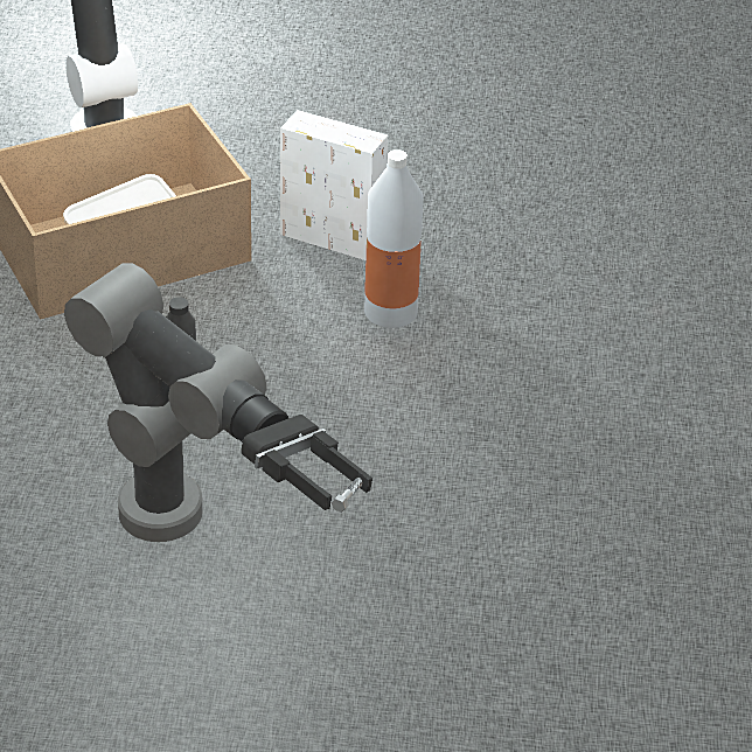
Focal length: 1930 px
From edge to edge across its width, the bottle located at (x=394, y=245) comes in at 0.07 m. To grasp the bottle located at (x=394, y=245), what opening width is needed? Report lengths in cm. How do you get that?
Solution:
Real span = 7.0 cm, as given
No estimate is needed, so the answer is 7.0 cm.
